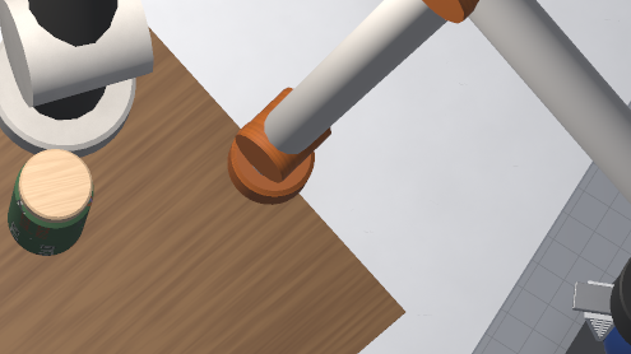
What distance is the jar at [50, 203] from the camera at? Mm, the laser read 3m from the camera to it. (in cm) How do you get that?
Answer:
Depth ≈ 300.0 cm, as given
There's nothing to calculate: the depth is 300.0 cm.
